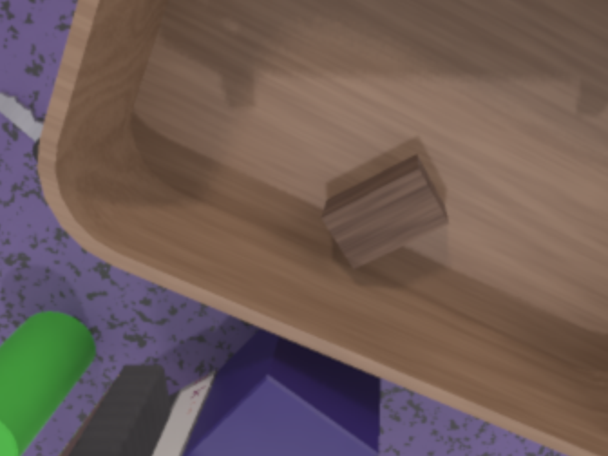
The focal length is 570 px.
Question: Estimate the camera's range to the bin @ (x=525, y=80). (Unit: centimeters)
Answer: The depth is 18.5 cm.

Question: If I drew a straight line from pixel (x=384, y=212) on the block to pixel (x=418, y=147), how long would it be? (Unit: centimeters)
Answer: About 2.7 cm apart.

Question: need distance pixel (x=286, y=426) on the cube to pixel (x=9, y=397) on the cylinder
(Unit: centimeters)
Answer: About 9.6 cm apart.

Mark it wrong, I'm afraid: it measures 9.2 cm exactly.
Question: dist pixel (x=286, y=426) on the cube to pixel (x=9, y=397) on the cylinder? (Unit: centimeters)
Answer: I get 9.2 cm.

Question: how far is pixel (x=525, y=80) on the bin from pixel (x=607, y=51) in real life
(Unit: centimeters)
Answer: 2.7 cm

